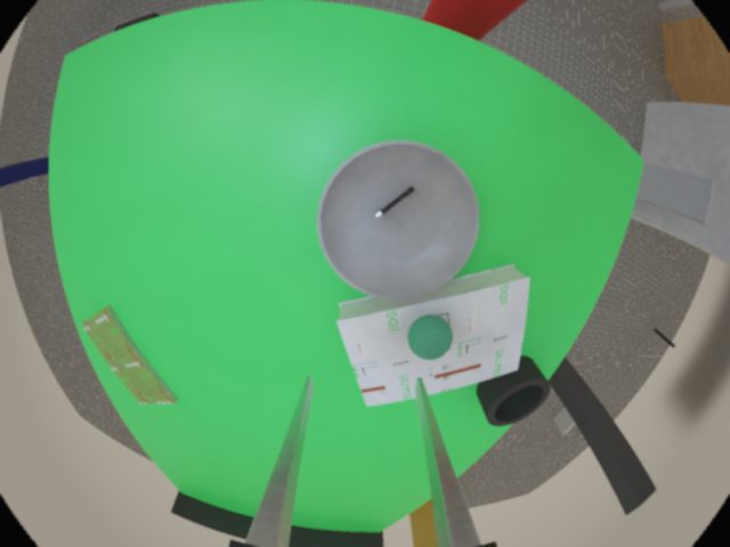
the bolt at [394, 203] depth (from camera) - 21.6 cm
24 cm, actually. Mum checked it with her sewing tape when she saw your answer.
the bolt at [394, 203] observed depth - 24 cm
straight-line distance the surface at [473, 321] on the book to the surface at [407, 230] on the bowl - 12.2 cm
